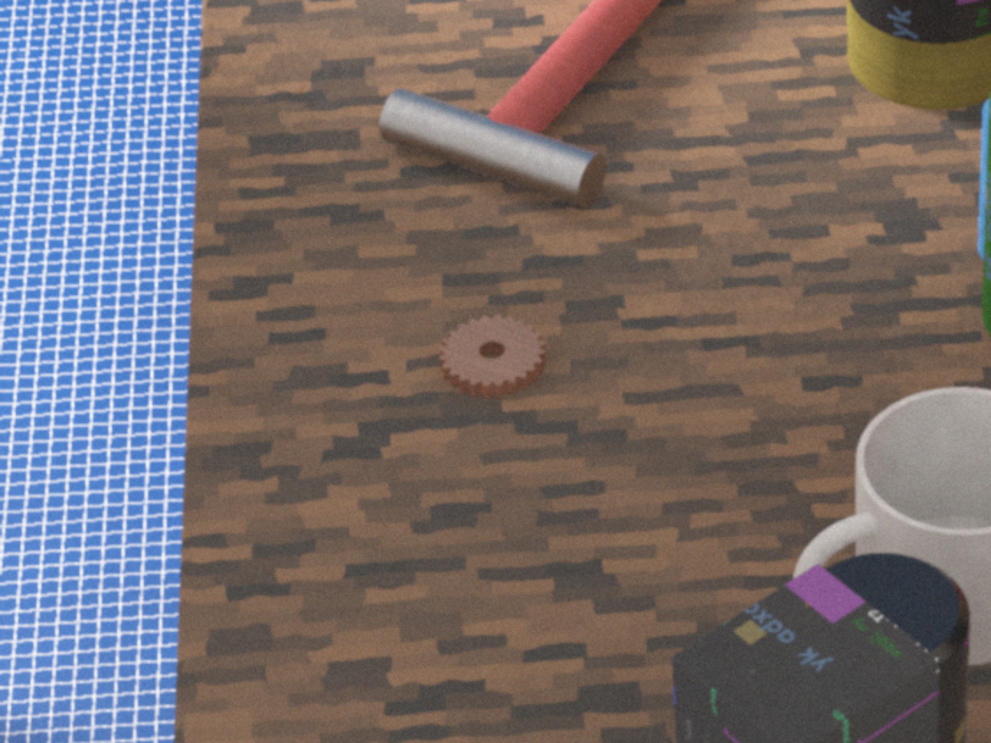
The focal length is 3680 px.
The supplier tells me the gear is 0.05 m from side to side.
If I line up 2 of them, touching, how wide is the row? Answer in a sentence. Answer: That would be 0.1 m.
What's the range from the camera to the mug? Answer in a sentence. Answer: That's 1.66 m.
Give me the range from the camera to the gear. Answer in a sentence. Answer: The depth is 1.74 m.
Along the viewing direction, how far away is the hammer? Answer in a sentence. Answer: That's 1.86 m.
